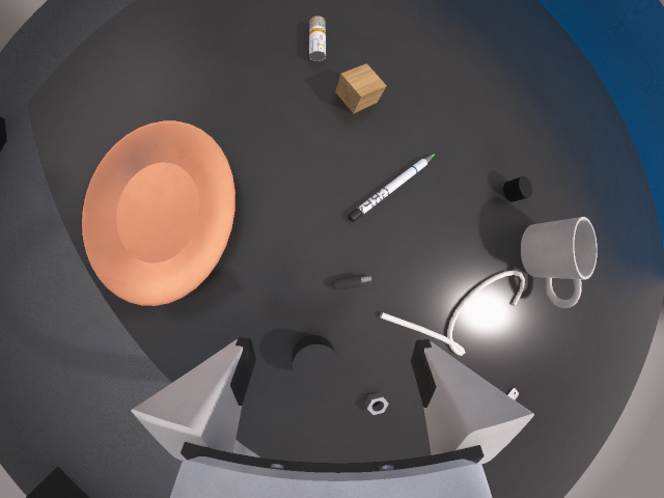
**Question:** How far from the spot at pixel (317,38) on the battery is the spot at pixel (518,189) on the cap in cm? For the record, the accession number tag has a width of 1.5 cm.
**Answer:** About 27.6 cm

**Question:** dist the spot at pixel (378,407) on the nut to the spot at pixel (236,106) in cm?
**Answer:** About 33.3 cm

